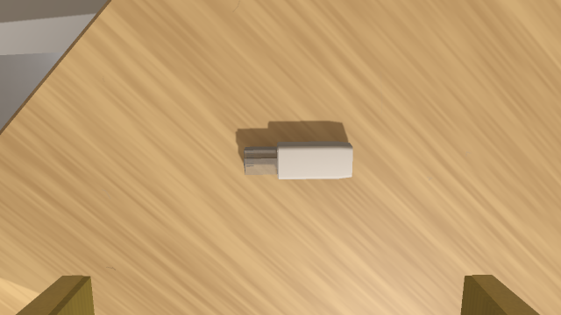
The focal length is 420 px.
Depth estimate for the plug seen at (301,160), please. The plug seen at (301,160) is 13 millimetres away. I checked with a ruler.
Roughly 188 millimetres. The 13 millimetres figure must have the wrong number or unit.
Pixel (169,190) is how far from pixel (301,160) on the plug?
~66 millimetres.
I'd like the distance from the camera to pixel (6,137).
~195 millimetres.
